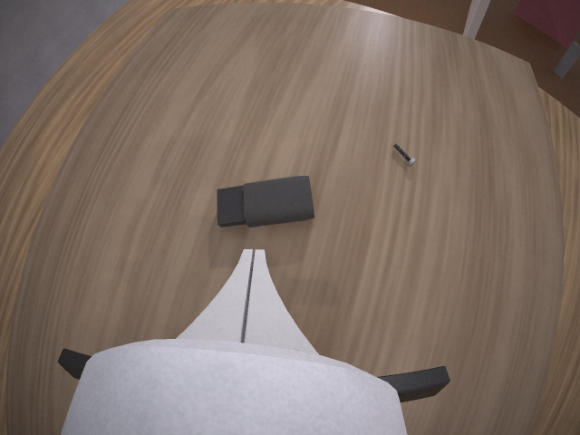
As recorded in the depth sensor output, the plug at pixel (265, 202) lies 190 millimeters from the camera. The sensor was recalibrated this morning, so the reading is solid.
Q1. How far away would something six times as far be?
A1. 1140 millimeters

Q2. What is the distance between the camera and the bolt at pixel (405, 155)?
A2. 204 millimeters

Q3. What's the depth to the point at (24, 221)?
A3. 240 millimeters

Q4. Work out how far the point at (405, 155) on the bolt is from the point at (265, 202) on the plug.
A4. 115 millimeters

